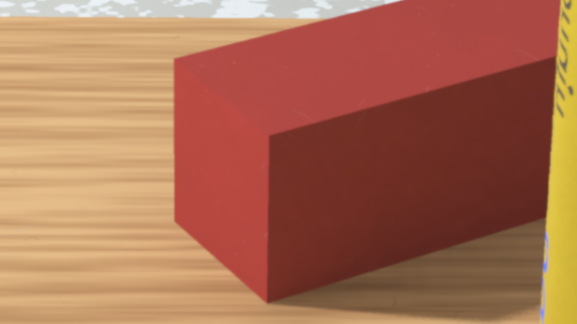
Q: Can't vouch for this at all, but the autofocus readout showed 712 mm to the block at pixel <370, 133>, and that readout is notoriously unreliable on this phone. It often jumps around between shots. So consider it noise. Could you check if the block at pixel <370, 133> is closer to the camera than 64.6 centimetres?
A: yes
